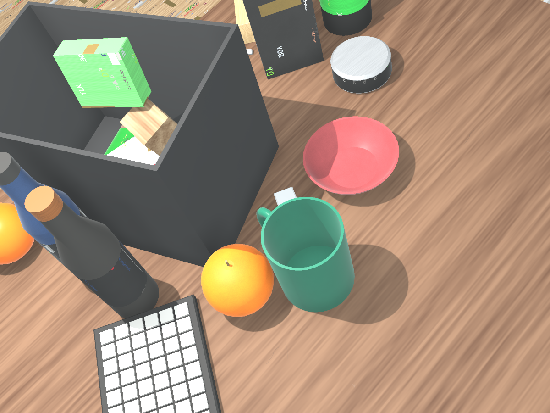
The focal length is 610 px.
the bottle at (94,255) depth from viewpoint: 25 inches
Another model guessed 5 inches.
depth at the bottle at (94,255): 25 inches
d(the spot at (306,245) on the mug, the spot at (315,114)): 8 inches
